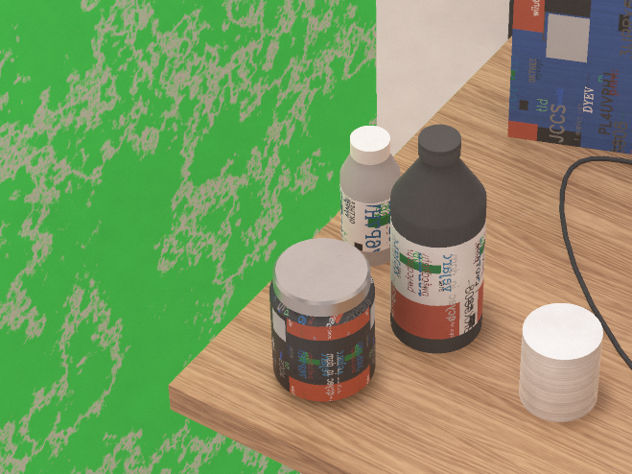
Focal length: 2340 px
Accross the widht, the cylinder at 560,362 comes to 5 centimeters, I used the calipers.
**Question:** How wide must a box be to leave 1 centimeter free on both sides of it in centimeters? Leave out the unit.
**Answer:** 7

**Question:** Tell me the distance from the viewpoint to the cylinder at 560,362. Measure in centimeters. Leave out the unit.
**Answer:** 148

